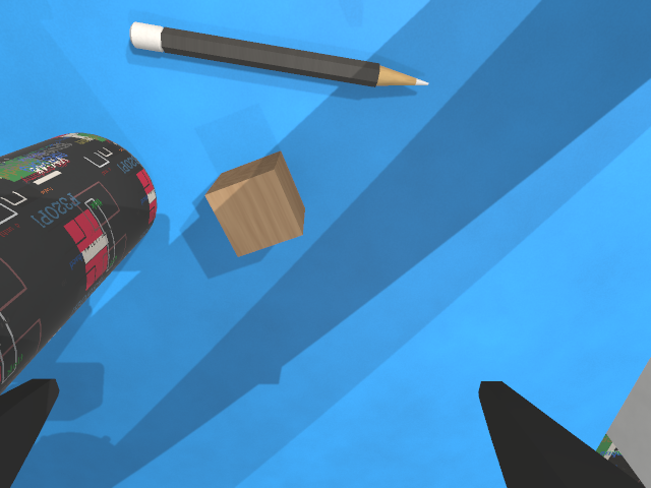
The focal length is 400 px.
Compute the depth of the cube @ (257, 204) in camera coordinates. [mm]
Approximately 151 millimetres.

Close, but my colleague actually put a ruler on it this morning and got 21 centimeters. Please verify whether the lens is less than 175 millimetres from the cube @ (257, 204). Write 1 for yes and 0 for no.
0

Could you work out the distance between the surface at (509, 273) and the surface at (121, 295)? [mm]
Approximately 273 millimetres.

